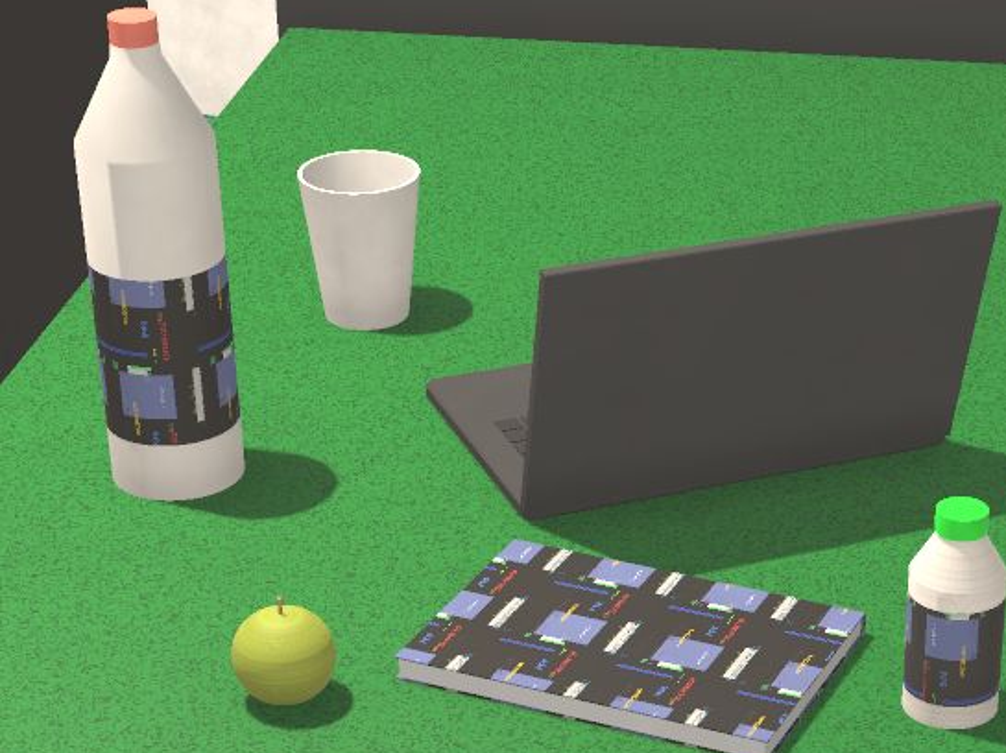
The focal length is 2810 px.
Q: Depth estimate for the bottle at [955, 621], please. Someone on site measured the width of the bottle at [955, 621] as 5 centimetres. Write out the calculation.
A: True span ~ 5.0 cm (as stated)
Opposite edges: (906, 609), (1002, 615)
Apparent span = sqrt((1002 - 906)**2 + (615 - 609)**2) = 96 px
Distance = focal length * true span / apparent span = 2810 * 5.0 / 96 = 146.4 cm
